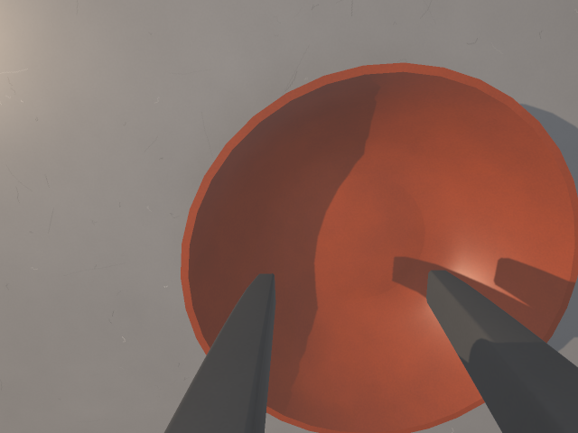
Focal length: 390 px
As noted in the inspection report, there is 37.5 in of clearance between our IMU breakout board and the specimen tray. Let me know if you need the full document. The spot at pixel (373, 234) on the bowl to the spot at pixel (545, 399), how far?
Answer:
4.9 in.
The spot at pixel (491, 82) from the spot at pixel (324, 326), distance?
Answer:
5.7 in.
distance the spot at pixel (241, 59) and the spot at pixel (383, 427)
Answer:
7.1 in.
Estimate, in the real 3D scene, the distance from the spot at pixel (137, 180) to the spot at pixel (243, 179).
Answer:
2.4 in.
